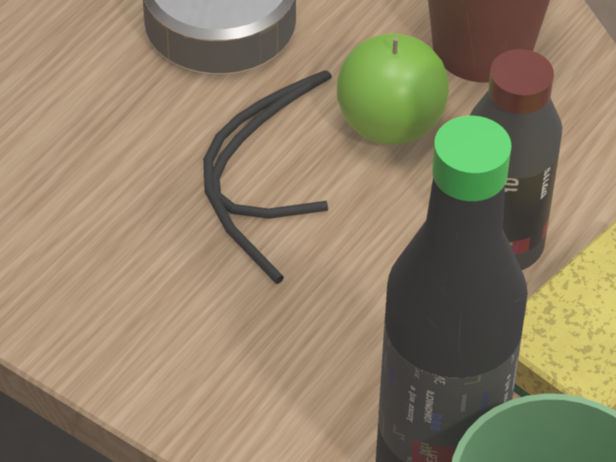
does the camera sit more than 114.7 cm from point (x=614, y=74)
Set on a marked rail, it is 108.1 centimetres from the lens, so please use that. no
